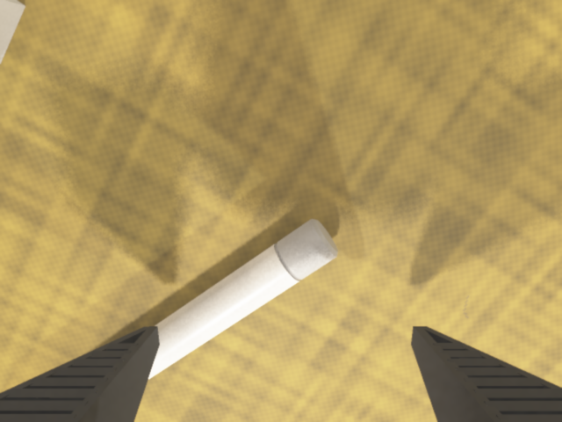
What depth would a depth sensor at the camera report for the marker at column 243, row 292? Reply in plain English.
The depth of the marker at column 243, row 292 is 11 cm.
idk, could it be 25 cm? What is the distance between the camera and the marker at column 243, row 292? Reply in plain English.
The camera sees the marker at column 243, row 292 at a depth of 11 cm.
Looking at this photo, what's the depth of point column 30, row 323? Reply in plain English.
In camera coordinates, point column 30, row 323 has a depth of 12.9 cm.
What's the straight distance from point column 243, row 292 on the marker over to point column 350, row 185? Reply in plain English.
Straight-line distance, point column 243, row 292 on the marker to point column 350, row 185: 4.2 cm.
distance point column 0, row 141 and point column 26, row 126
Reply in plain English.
The segment joining point column 0, row 141 and point column 26, row 126 has a length of 0.9 cm.
